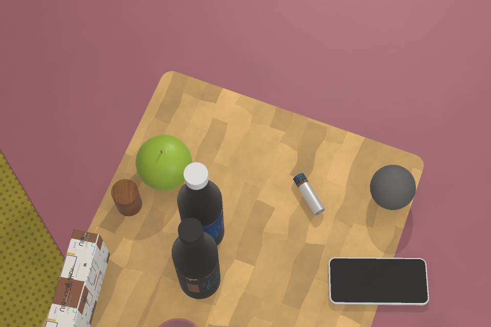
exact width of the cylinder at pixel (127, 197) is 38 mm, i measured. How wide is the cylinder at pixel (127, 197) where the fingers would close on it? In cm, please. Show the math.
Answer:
Real size = 3.8 cm (your figure)
There's nothing to calculate: the width is 3.8 cm.
